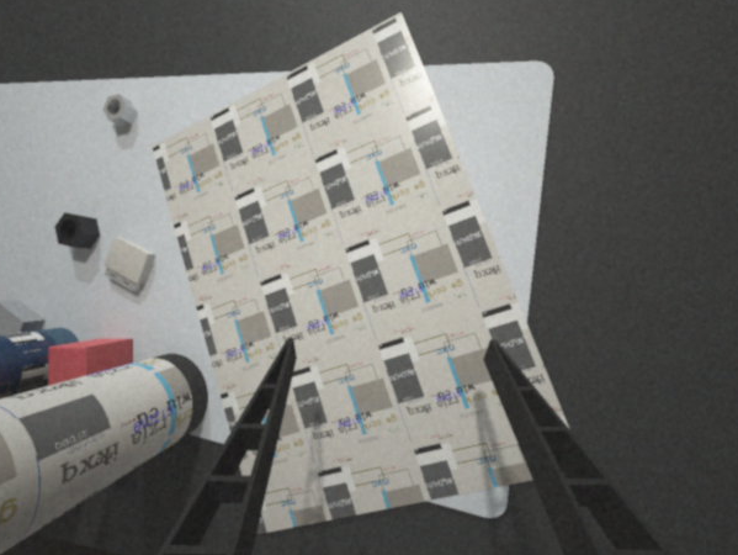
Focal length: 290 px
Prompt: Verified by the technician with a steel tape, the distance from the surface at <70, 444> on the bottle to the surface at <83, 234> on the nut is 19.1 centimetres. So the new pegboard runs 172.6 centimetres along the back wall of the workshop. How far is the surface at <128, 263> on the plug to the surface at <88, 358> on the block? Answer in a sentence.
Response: I get 8 centimetres.

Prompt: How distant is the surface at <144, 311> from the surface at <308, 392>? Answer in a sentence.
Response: I get 16.6 centimetres.

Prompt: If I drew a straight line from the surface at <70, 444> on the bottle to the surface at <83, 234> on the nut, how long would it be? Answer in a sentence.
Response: It comes to 19.1 centimetres.

